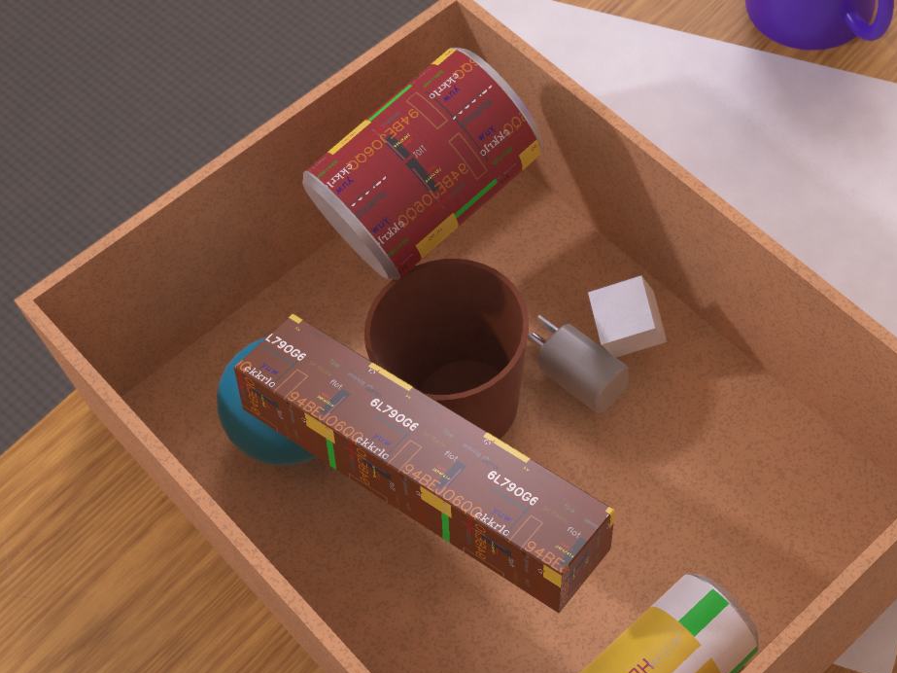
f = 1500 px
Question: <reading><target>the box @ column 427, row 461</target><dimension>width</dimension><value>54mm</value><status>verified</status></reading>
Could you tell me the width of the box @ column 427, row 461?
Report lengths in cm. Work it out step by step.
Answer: True size = 5.4 cm (as stated)
So the width is 5.4 cm.
